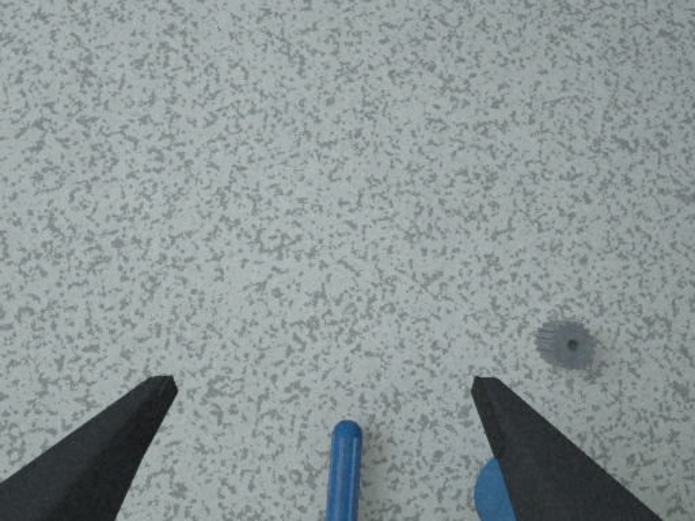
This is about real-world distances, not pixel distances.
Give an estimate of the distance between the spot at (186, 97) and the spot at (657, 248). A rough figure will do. About 32 cm.
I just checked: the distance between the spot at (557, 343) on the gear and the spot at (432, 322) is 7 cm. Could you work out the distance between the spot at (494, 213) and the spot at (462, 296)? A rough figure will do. About 6 cm.
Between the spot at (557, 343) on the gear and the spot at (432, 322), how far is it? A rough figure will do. 7 cm.
